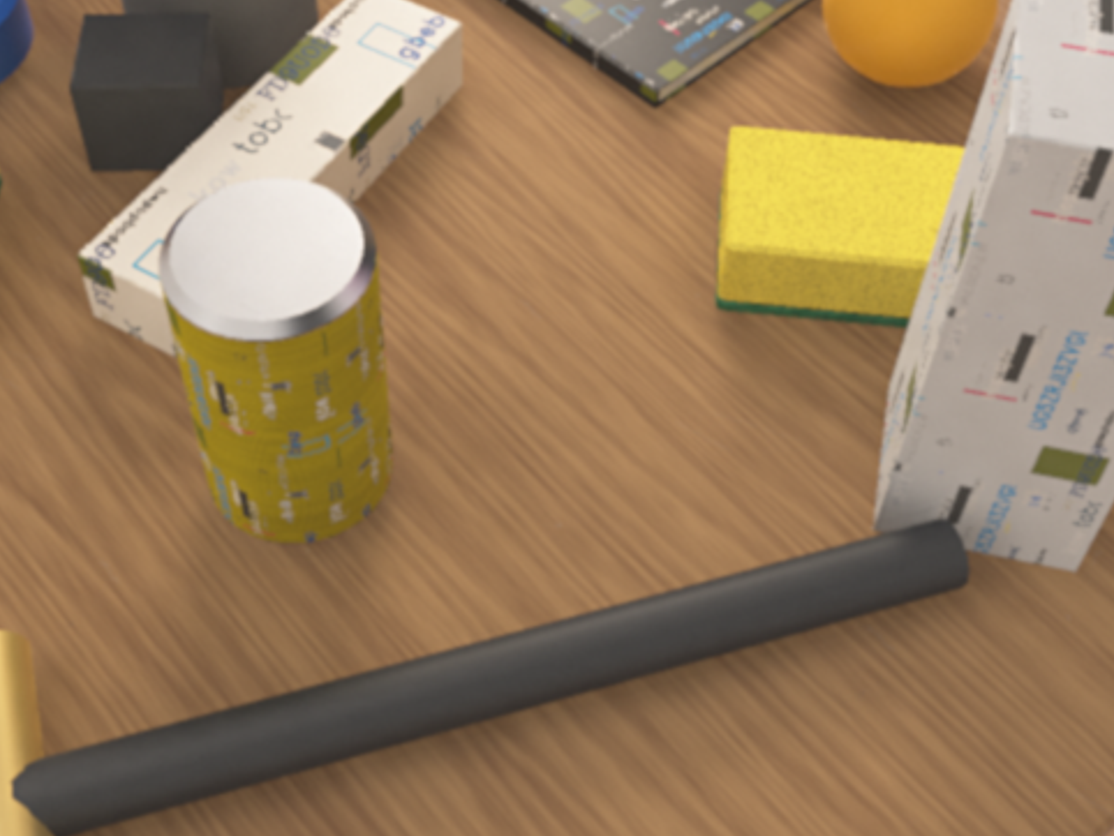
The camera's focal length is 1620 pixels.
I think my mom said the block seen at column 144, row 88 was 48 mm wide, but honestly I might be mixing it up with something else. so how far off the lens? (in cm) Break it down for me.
Physical size: about 6.4 cm
Opposite edges: (70, 92), (223, 92)
Size in pixels = 223 - 70 = 153 px
Depth = focal length * physical size / size in pixels = 1620 * 6.4 / 153 = 67.8 cm
